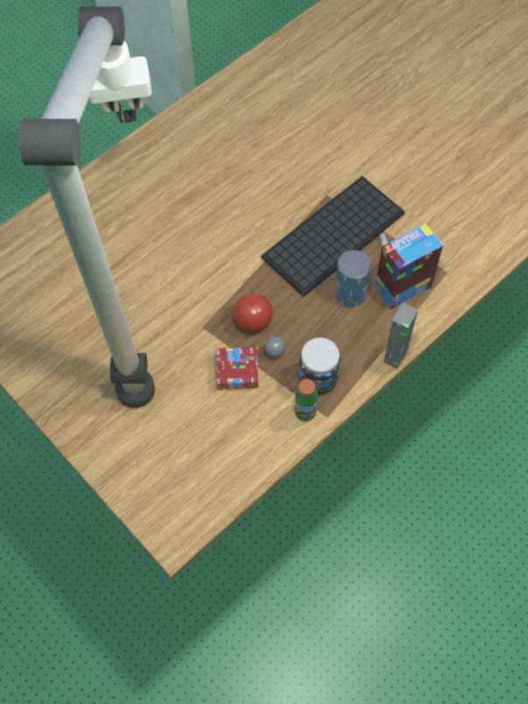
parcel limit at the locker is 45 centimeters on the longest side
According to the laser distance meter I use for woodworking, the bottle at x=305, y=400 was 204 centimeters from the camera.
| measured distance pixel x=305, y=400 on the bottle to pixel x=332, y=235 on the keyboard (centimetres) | 47 |
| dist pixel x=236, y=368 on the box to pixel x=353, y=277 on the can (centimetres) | 32 |
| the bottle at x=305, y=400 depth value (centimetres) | 204 |
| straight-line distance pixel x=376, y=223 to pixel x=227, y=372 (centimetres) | 52 |
